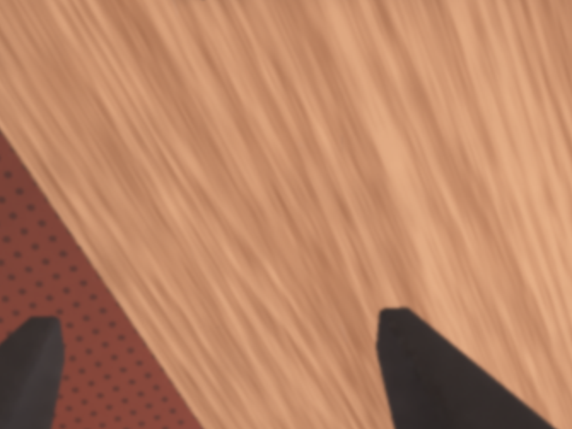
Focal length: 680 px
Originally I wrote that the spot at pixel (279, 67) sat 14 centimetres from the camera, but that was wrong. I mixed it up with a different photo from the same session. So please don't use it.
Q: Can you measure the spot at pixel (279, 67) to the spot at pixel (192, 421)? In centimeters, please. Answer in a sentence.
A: The straight-line distance between the spot at pixel (279, 67) and the spot at pixel (192, 421) is 143 centimetres.
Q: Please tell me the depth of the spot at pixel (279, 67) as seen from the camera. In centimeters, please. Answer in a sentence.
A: Seen from the camera, the spot at pixel (279, 67) lies at a depth of 35 centimetres.
